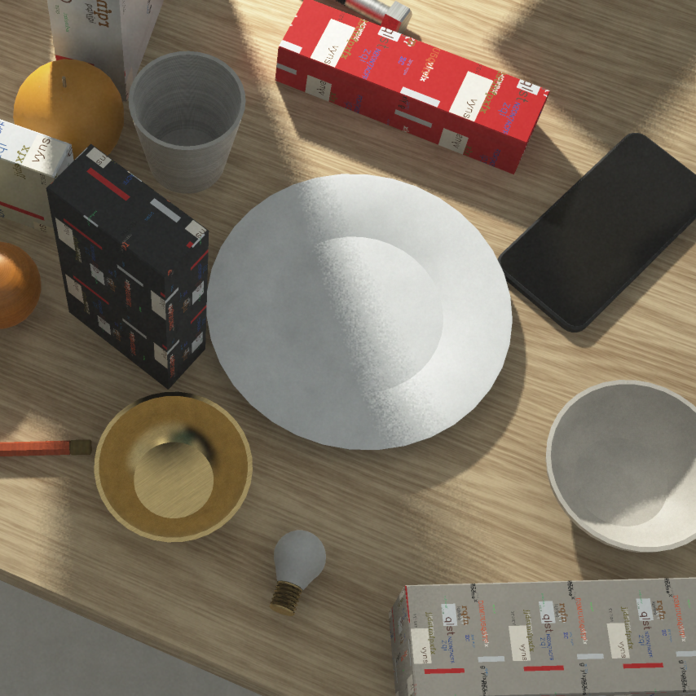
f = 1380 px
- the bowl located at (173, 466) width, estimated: 10.1 cm
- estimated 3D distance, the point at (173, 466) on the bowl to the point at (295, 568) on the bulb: 11 cm
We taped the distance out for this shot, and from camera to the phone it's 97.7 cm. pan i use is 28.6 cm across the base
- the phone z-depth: 97.7 cm
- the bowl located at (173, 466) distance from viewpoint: 91.5 cm
